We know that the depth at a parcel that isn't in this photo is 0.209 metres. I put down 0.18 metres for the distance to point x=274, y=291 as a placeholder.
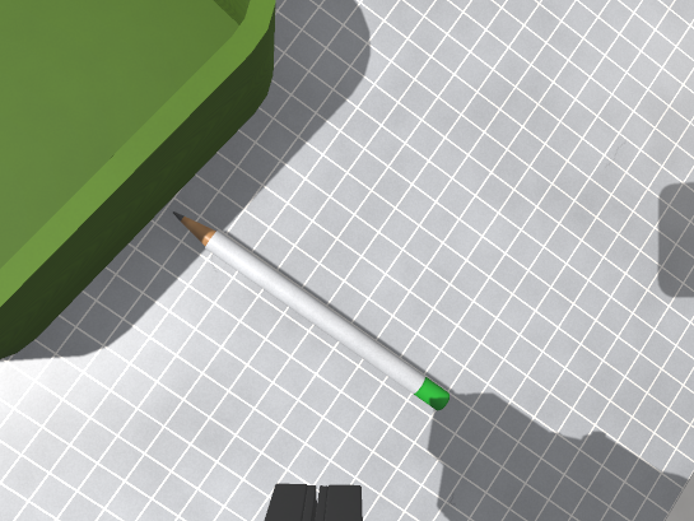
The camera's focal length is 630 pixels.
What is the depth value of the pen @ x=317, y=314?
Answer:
0.245 metres
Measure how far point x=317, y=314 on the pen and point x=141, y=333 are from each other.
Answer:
0.068 metres
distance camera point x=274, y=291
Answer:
0.244 metres
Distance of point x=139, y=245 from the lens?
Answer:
0.246 metres
